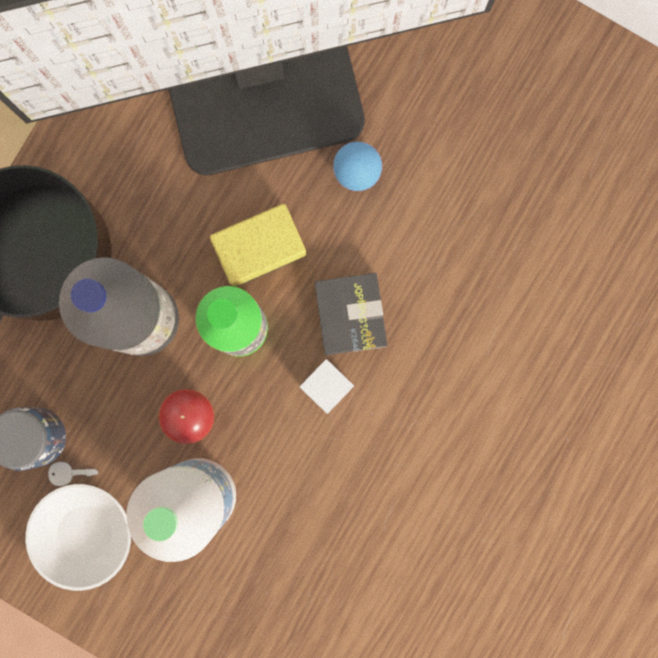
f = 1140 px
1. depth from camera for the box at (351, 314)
Around 132.4 cm.
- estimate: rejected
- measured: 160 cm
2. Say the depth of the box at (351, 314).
The camera is 160 cm from the box at (351, 314).
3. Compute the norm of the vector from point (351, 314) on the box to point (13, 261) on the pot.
49.1 cm
